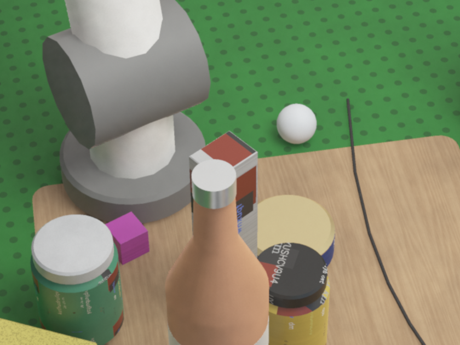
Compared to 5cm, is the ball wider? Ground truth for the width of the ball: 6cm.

Yep

